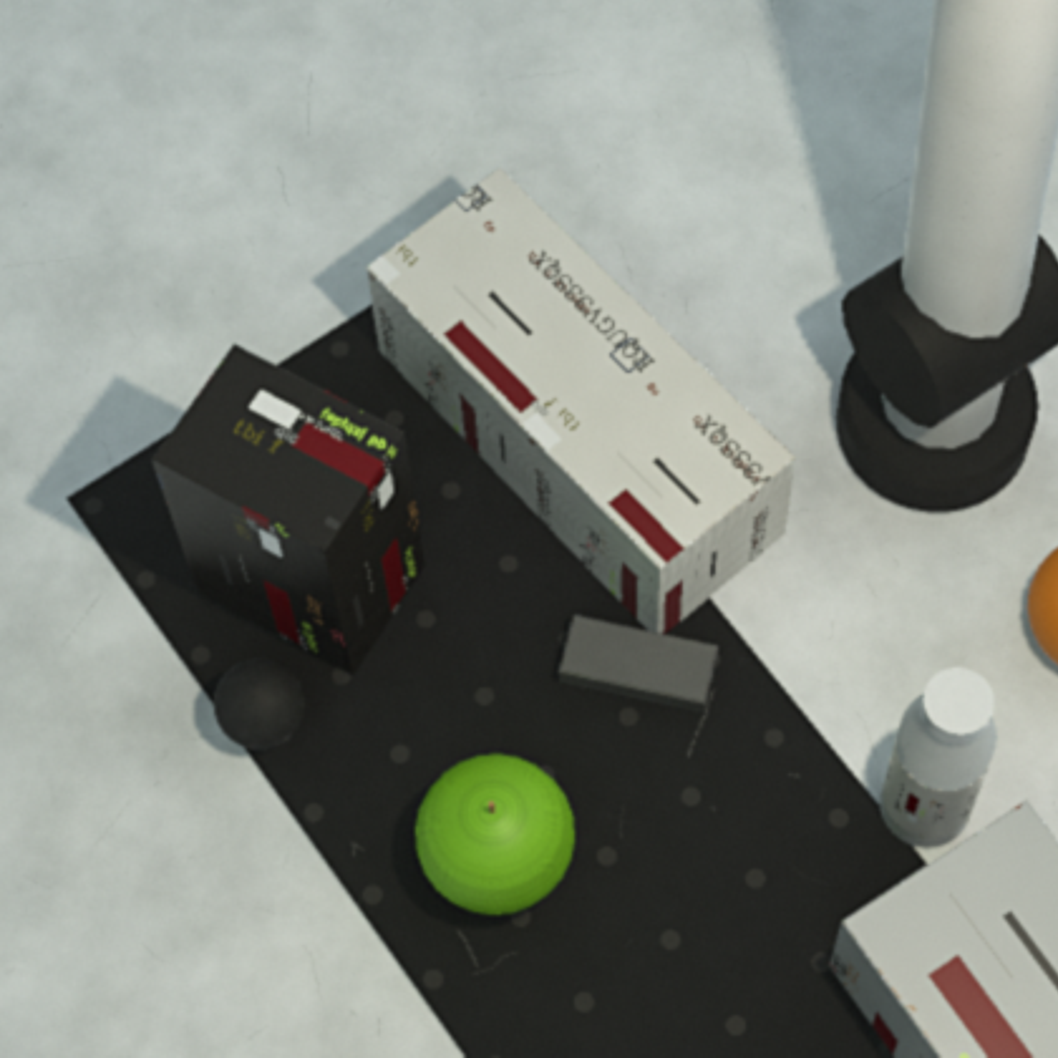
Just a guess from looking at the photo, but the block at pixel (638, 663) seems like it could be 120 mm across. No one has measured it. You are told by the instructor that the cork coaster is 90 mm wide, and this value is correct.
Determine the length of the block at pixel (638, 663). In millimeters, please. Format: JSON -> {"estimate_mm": 72}
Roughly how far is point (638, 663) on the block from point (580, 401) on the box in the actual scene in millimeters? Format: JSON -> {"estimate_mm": 130}
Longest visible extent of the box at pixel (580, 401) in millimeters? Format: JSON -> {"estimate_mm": 228}
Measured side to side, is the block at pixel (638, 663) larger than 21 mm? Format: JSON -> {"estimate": true}
